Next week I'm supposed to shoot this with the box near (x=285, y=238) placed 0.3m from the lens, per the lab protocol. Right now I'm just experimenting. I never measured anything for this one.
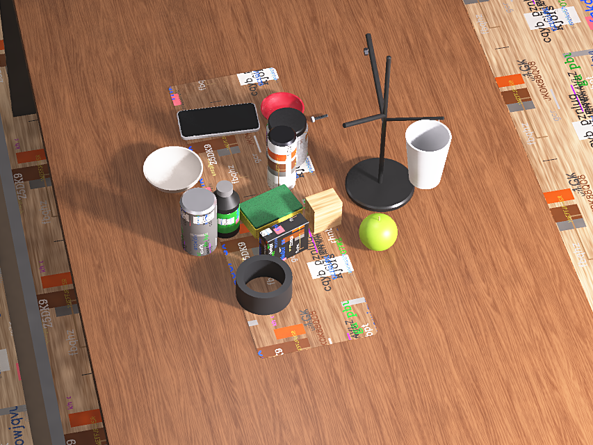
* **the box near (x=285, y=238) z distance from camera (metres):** 3.78
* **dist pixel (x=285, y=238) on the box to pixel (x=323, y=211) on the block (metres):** 0.1
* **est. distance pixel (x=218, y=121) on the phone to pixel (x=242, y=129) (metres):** 0.05
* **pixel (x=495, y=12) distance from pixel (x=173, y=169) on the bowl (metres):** 1.54
